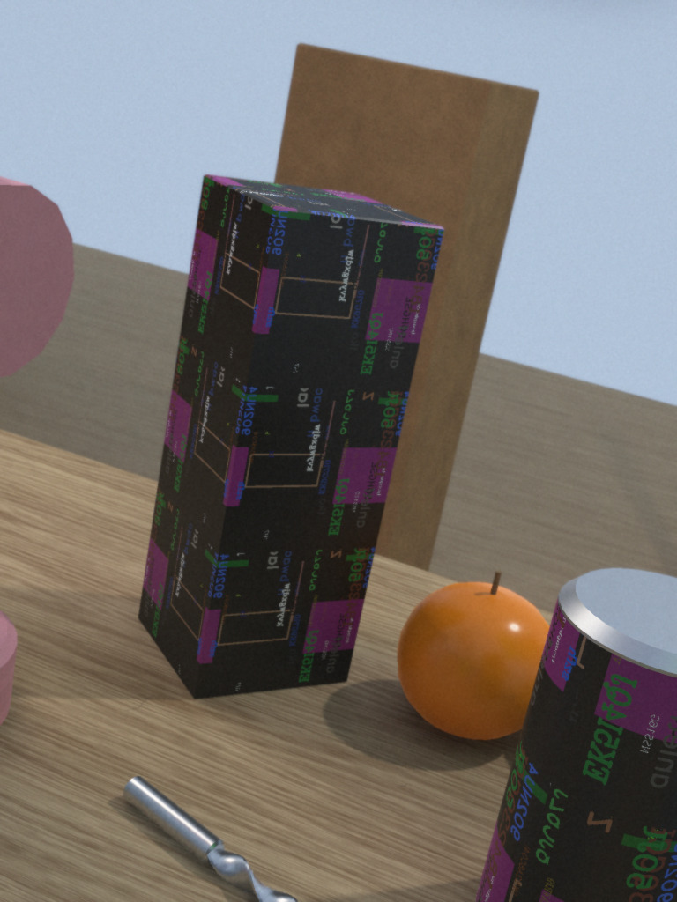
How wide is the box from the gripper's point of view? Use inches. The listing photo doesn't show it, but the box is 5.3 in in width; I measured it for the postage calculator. 5.3 in
